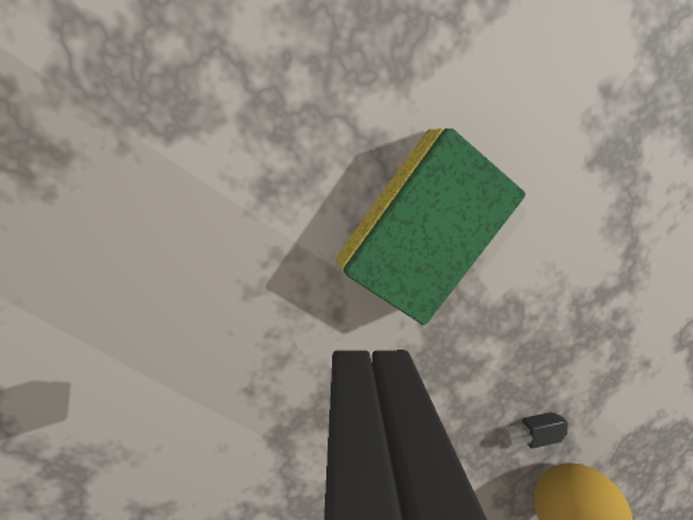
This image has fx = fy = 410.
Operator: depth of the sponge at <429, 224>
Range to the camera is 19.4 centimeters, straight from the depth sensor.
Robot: 19.4 centimeters
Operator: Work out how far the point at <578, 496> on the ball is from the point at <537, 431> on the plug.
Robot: 4.1 centimeters
